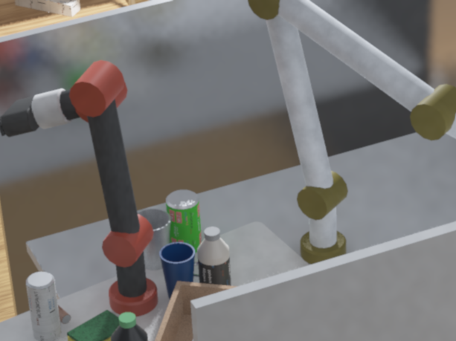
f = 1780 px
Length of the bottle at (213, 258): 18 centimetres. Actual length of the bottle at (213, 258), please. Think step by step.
True span = 18.0 cm (as stated)
There's nothing to calculate: the length is 18.0 cm.
